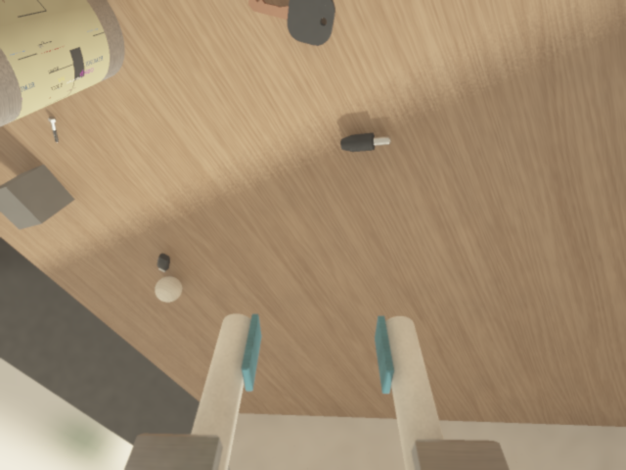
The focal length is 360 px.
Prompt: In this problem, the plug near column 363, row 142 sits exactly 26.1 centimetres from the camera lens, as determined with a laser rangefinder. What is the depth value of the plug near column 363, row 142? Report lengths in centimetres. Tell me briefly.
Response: According to the information above, 26.1 centimeters.

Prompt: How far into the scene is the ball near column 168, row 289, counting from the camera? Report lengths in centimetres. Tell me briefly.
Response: That's 44.7 centimeters.

